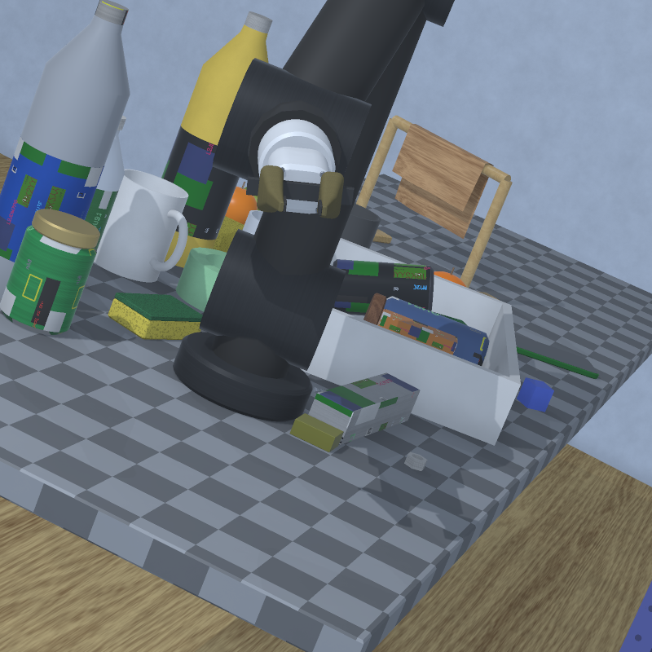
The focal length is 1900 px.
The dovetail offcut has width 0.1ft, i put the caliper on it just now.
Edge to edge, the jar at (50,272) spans 0.2ft.
